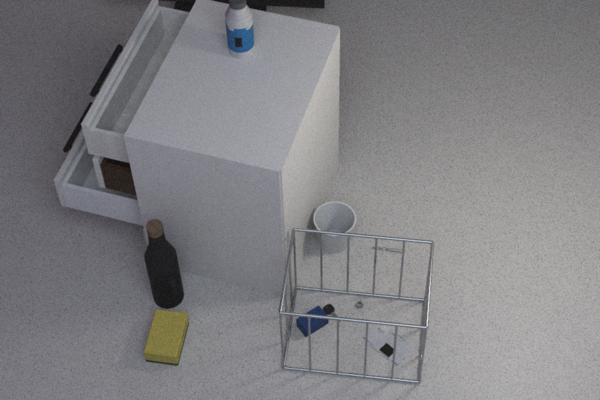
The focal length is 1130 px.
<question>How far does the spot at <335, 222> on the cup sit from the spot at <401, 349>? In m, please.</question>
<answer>0.31 m</answer>
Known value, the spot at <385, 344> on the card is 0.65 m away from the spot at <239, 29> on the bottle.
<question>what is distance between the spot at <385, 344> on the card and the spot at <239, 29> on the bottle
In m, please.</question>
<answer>0.65 m</answer>
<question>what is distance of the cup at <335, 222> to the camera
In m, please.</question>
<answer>2.28 m</answer>
